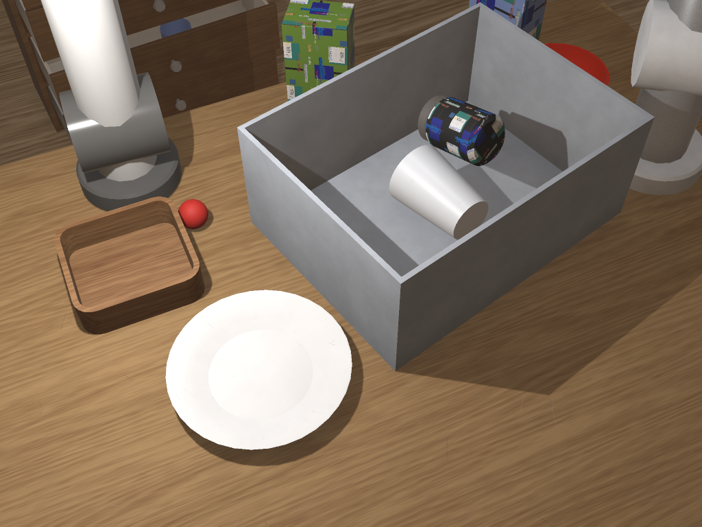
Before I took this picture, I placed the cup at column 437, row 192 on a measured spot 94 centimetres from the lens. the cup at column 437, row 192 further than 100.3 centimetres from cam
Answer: no
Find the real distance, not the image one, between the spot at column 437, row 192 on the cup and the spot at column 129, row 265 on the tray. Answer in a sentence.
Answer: A straight line from the spot at column 437, row 192 on the cup to the spot at column 129, row 265 on the tray would be 35.5 centimetres long.
